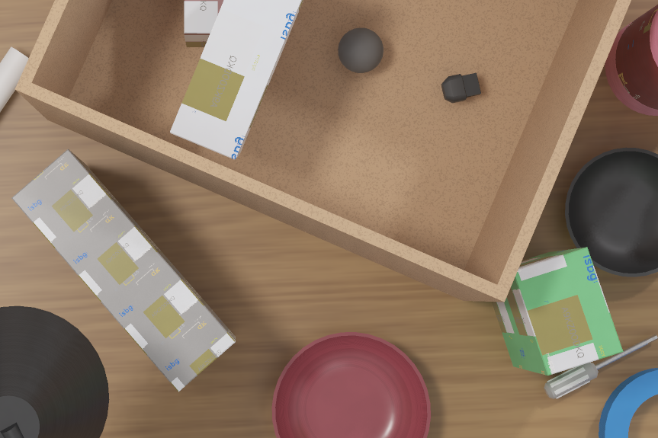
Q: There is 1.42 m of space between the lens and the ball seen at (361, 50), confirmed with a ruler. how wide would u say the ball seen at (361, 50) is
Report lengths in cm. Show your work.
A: Distance = 142.0 cm (from the question)
Endpoints: (338, 50), (383, 50)
Size in pixels = 383 - 338 = 45 px
Focal length ≈ 1630 px
True size = distance · size in pixels / focal length = 142.0 · 45 / 1630 = 3.9 cm
